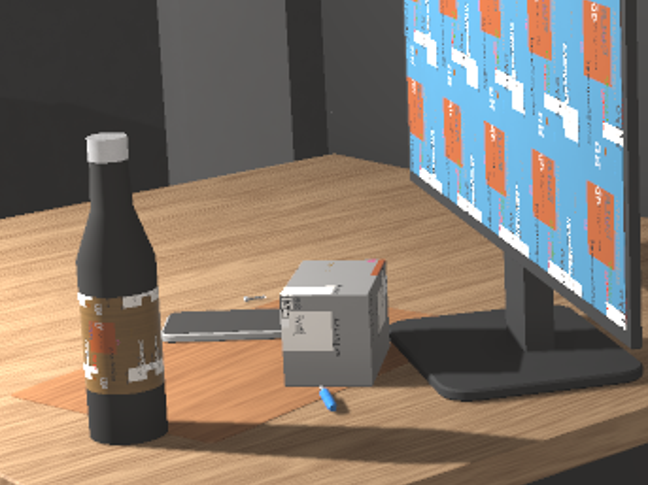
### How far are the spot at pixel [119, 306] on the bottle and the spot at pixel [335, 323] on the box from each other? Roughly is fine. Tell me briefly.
Somewhere around 0.2 m.

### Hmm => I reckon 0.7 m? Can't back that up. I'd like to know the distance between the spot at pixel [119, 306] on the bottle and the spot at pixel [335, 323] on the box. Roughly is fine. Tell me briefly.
Straight line: 0.2 m.

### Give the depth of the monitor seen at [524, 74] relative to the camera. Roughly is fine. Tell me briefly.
Roughly 1.6 m.

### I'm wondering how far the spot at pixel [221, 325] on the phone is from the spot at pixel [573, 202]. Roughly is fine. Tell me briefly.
approx 0.4 m

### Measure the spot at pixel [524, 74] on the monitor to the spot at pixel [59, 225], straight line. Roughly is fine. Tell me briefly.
About 0.8 m.

